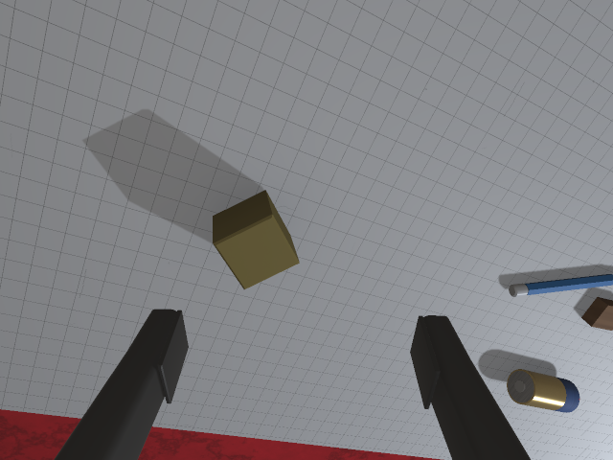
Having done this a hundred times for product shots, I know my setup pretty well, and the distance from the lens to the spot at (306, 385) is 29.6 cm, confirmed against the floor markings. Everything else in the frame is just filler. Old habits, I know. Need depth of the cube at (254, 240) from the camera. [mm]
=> 197
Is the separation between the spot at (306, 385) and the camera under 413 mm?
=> Yes
